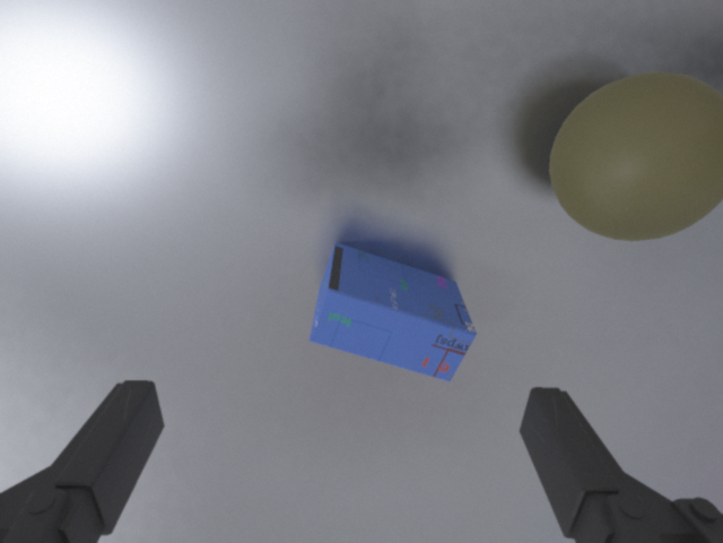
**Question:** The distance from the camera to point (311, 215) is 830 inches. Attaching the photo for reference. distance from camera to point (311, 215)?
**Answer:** That 830 inches doesn't fit this picture. I'd estimate 9 inches.

